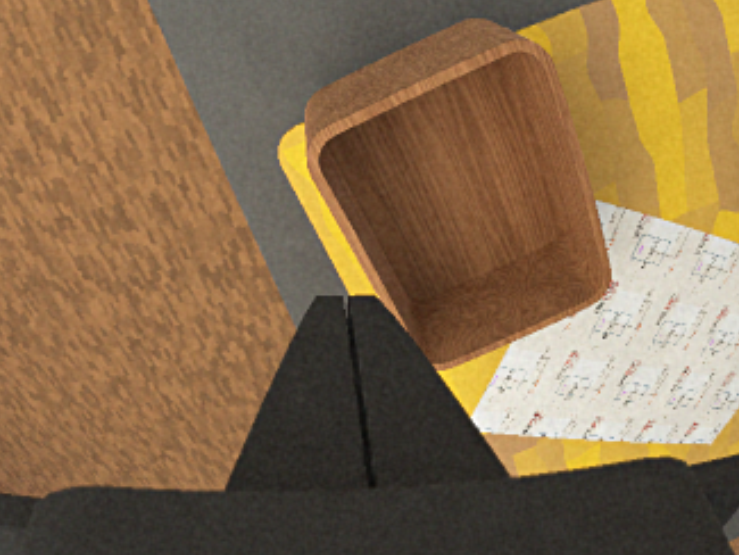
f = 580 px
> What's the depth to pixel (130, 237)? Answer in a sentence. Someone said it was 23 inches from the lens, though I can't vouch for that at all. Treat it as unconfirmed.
Measured from the camera, pixel (130, 237) is 47.7 inches away.
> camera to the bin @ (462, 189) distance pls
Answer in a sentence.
The distance between the lens and the bin @ (462, 189) is 13.3 inches.
